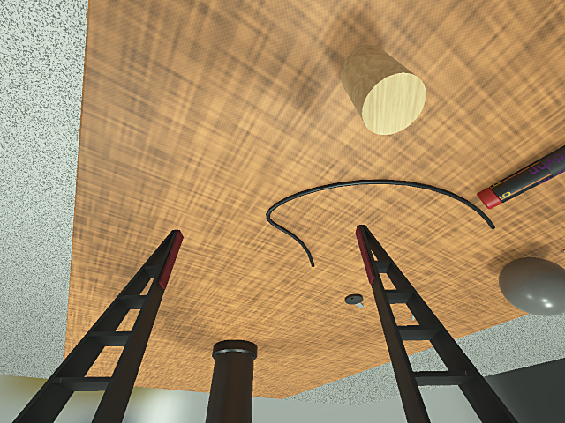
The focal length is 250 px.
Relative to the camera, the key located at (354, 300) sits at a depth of 38 cm.
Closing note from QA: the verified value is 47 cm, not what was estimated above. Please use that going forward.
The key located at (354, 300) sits 47 cm from the camera.
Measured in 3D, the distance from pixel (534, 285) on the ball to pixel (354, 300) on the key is 25 cm.
